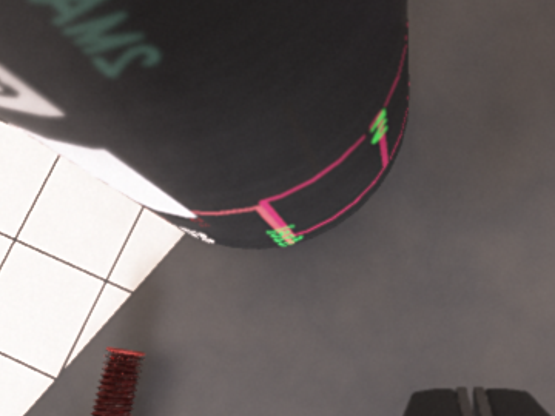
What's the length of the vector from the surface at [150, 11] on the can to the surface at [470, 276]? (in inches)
4.1 in
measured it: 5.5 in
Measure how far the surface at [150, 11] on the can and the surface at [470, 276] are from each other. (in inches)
5.5 in
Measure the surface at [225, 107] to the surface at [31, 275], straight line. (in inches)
5.4 in
